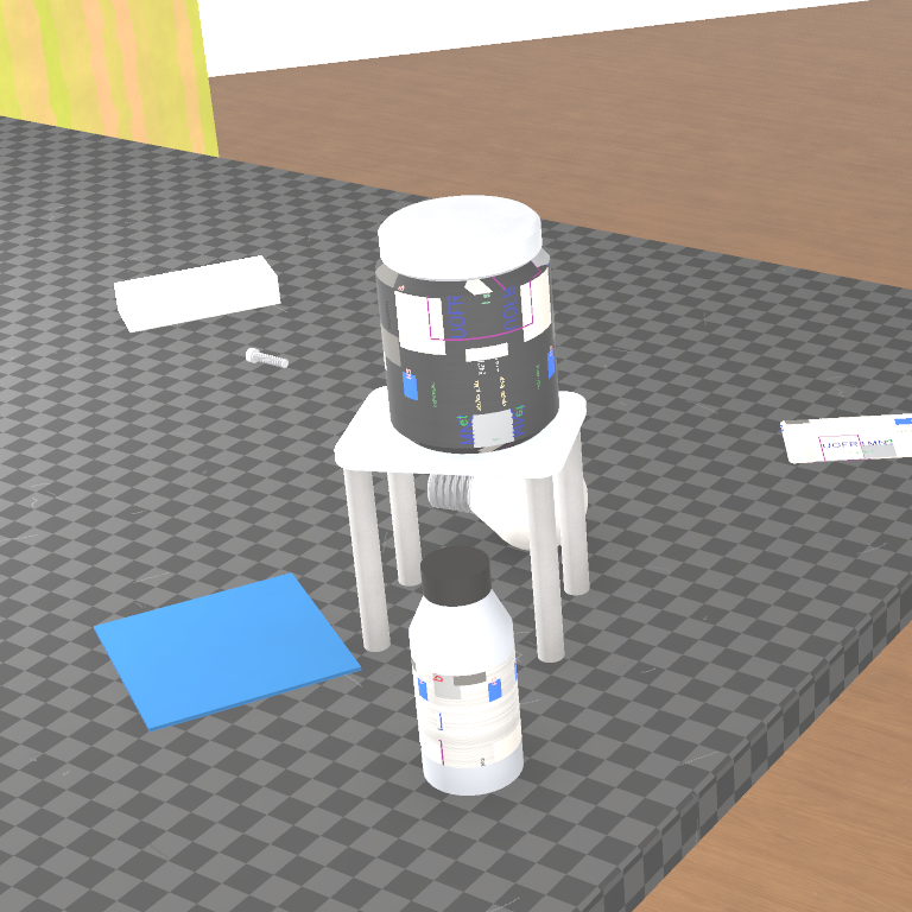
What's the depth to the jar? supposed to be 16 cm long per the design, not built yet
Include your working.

Physical size ≈ 12.3 cm
Endpoints: (458, 196), (474, 453)
Size in the image = √((474 − 458)² + (453 − 196)²) = 257 px
Focal length ≈ 2150 px
Depth = focal length × physical size / size in the image = 2150 × 12.3 / 257 = 102.9 cm
